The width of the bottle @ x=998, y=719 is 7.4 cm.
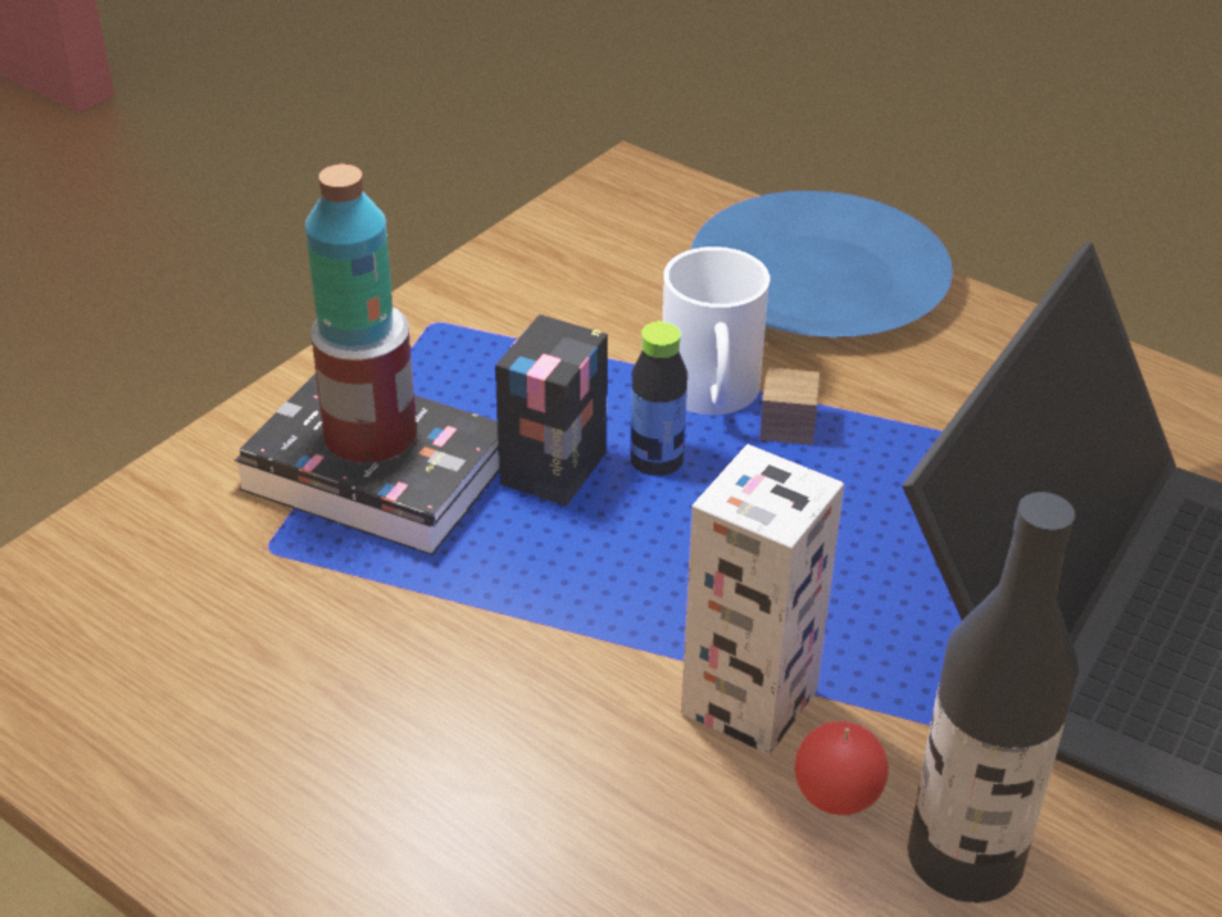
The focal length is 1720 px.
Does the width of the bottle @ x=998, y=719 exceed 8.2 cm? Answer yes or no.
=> no
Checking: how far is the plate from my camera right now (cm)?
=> That's 164.3 cm.
